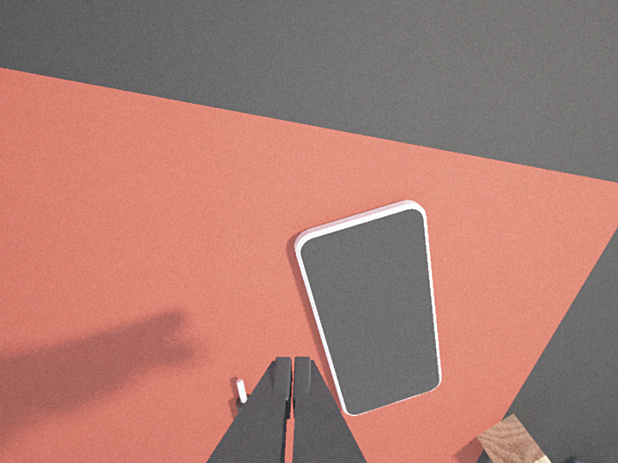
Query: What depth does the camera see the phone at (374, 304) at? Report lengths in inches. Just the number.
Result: 8.4
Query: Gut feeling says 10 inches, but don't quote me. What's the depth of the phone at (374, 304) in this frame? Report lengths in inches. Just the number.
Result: 8.4
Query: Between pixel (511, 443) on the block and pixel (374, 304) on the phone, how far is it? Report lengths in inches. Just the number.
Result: 7.3
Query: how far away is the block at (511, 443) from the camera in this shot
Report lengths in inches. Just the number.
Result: 11.3
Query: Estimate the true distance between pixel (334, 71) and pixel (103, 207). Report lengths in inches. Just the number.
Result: 4.7
